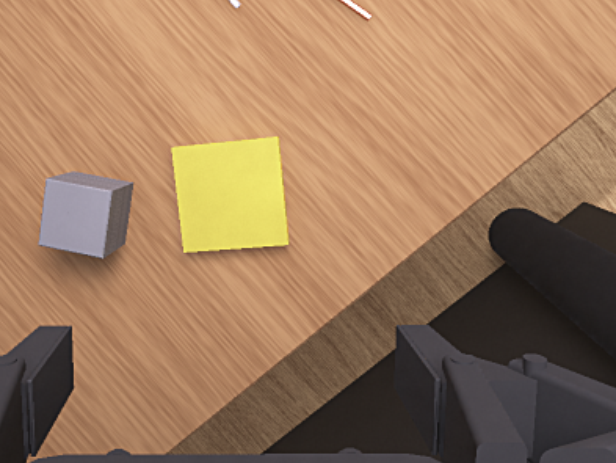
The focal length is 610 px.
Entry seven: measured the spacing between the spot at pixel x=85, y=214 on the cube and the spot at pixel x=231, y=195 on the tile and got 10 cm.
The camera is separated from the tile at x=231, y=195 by 42.2 cm.
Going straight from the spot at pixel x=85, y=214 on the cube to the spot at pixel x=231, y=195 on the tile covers 10 cm.
